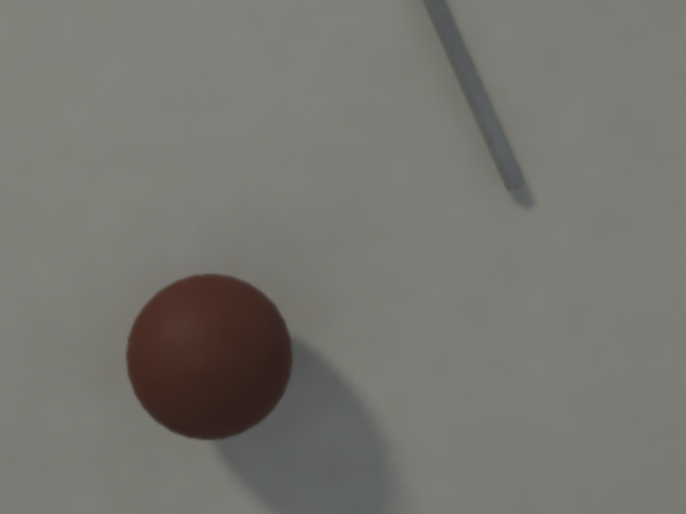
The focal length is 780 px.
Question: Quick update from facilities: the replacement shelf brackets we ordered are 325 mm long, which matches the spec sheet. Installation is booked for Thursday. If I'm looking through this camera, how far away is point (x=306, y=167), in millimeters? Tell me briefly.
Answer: The camera sees point (x=306, y=167) at a depth of 205 mm.

